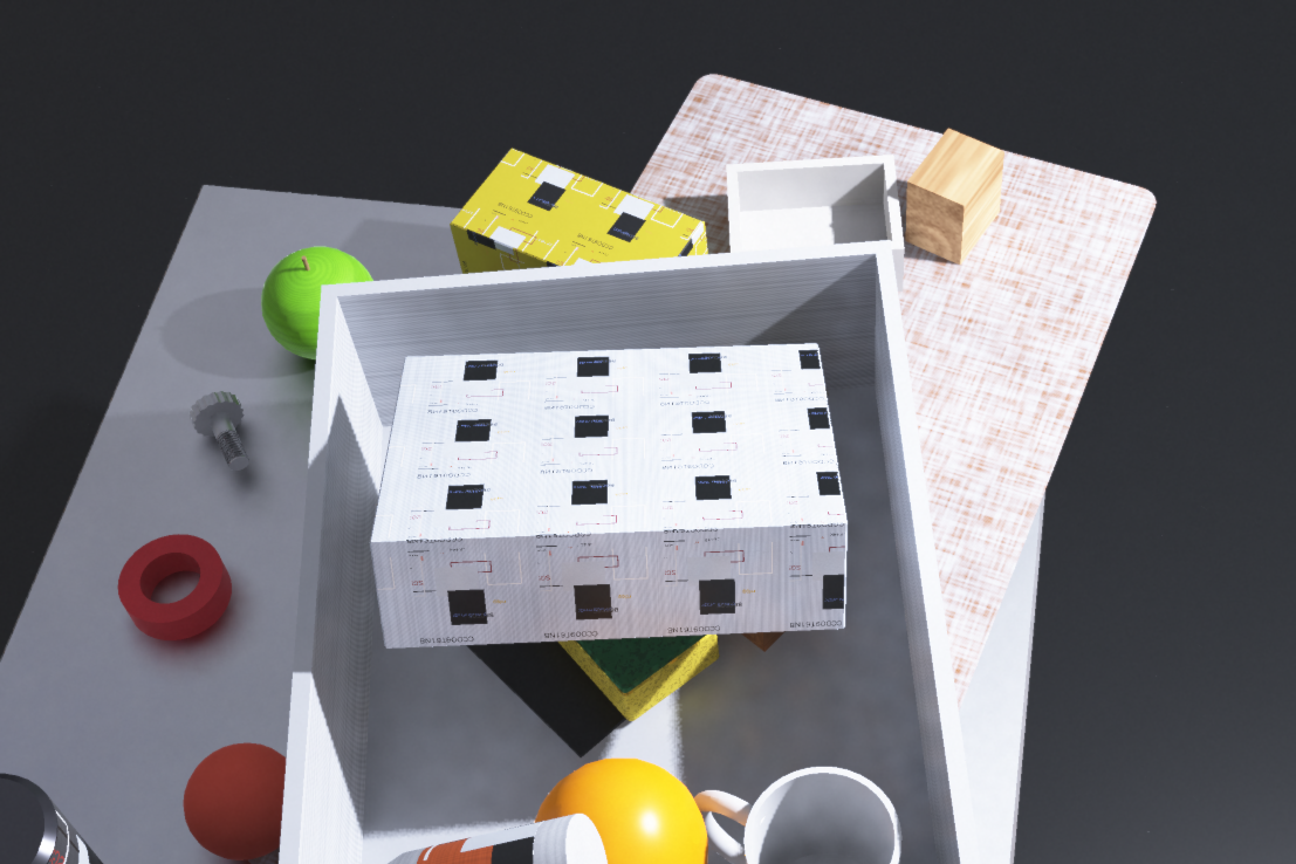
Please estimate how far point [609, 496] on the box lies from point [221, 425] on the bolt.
326 mm
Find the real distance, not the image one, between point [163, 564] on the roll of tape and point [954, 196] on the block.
490 mm
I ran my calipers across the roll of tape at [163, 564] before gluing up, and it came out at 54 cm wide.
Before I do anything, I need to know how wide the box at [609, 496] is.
208 mm
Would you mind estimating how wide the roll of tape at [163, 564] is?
About 54 mm, going by the photo. Is 54 cm a typo?
